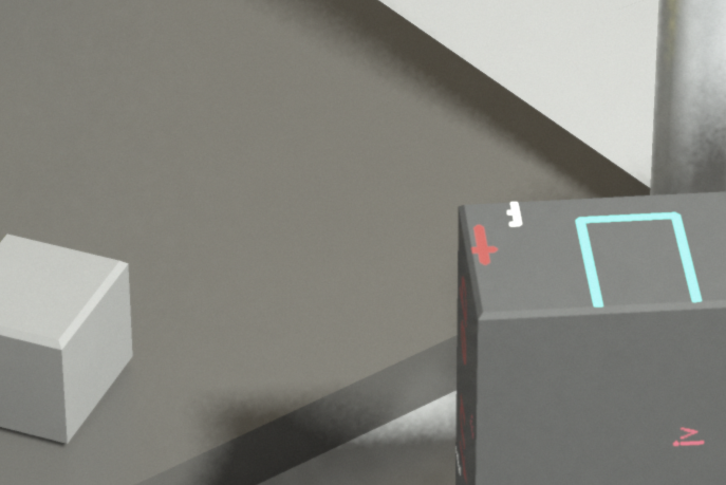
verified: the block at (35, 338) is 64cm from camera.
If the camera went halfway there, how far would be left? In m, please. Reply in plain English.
It works out to 0.32 m.
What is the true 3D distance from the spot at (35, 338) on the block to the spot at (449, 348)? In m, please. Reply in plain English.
I get 0.074 m.
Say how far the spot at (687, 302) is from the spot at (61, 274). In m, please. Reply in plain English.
It comes to 0.123 m.
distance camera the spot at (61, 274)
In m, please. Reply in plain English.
That's 0.653 m.
